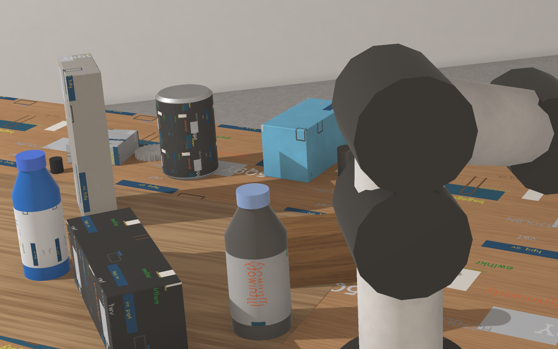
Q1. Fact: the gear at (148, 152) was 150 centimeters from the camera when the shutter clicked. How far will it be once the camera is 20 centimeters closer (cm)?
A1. 130 centimeters

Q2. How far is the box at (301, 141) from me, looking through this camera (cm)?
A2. 136 centimeters

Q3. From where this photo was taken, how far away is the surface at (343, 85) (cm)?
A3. 81.6 centimeters

